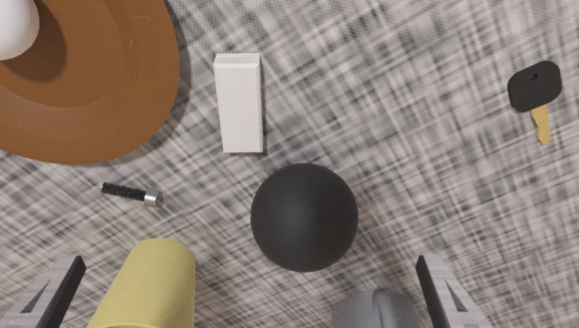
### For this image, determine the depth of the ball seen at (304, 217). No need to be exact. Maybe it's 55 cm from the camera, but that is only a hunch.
21 cm

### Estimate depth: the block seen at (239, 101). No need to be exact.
22 cm

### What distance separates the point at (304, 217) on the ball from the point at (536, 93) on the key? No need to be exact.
15 cm

